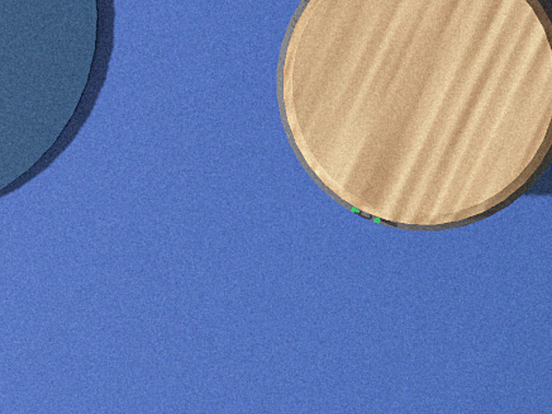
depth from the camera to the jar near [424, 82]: 23.4 in
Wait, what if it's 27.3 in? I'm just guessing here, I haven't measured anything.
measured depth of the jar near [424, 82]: 23.4 in
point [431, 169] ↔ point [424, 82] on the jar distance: 0.7 in
